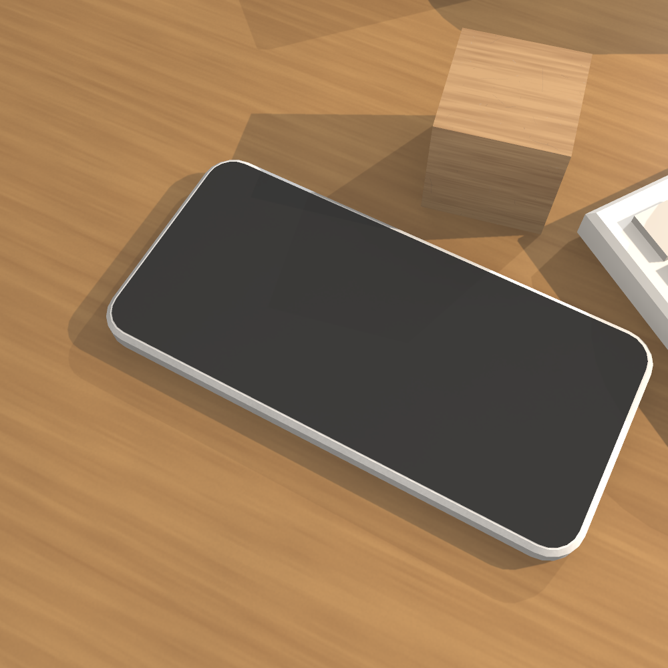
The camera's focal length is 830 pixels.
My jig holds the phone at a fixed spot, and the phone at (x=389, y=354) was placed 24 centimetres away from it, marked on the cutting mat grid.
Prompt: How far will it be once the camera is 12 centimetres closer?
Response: 12 centimetres.

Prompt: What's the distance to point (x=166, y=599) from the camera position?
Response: ~21.9 centimetres.

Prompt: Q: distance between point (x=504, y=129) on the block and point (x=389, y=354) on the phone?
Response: ~7.1 centimetres.

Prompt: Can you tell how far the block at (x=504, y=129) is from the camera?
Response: ~23.6 centimetres.

